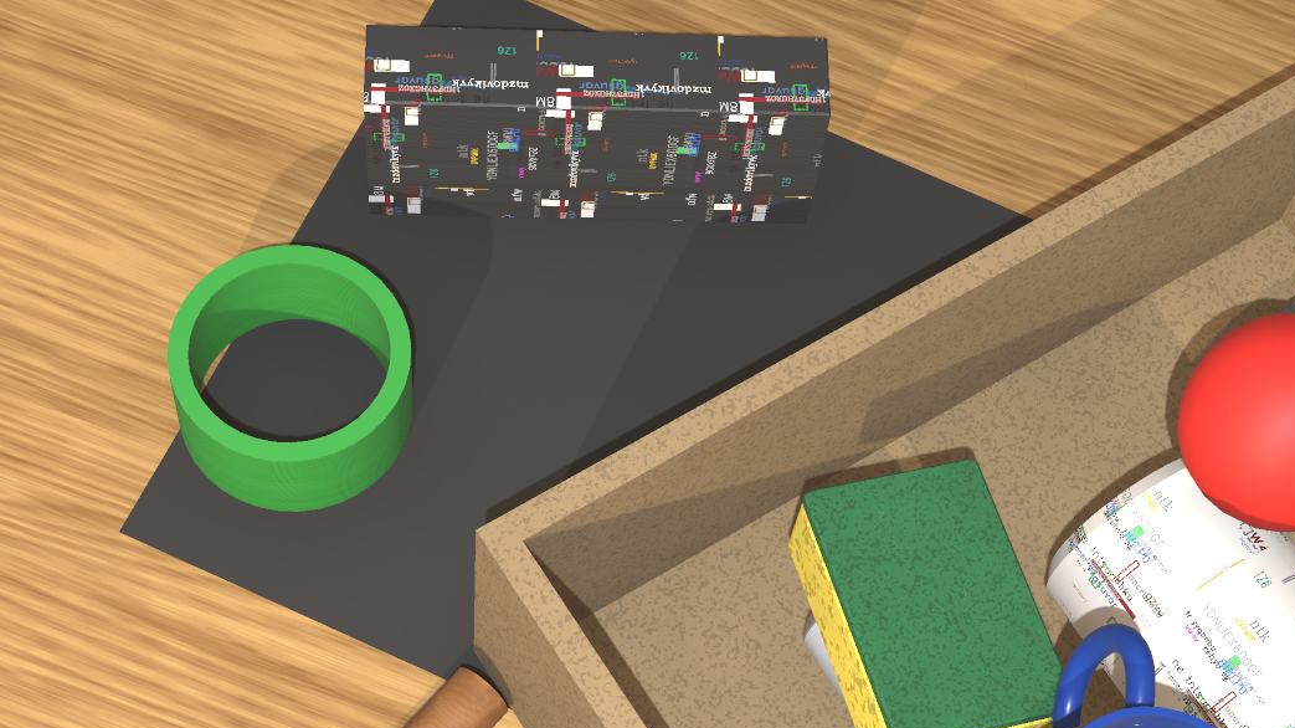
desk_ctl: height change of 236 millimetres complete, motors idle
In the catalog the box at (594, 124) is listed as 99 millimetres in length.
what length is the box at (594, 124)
99 millimetres
